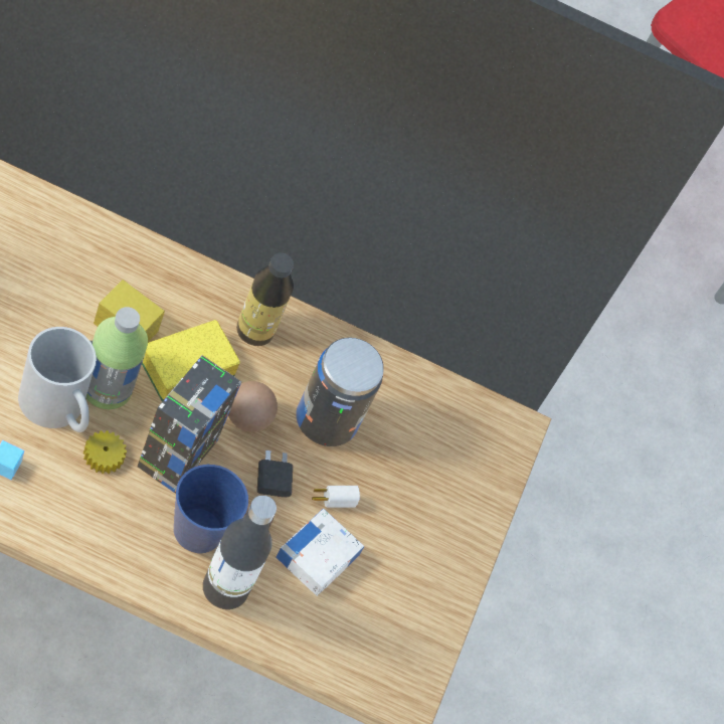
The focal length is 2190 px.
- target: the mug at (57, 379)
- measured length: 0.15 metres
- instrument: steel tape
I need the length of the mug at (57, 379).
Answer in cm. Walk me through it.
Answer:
True size = 15.0 cm (your figure)
No estimate is needed, so the answer is 15.0 cm.
